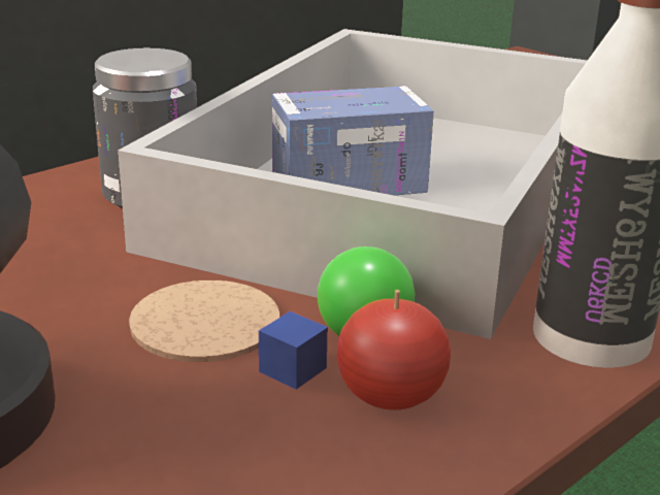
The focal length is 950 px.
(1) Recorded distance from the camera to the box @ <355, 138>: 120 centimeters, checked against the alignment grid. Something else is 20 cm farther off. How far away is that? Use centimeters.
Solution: 140 cm
